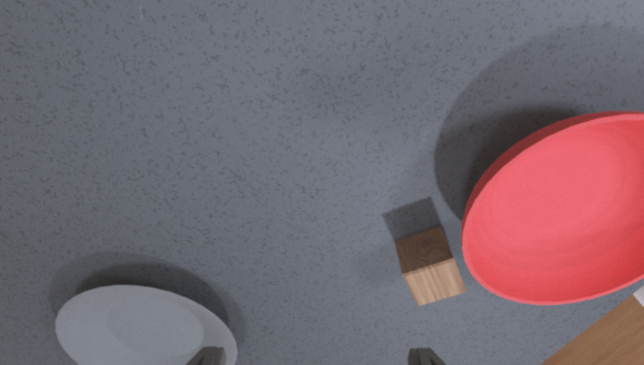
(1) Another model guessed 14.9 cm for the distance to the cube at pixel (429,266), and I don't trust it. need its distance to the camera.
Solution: ~25.8 cm
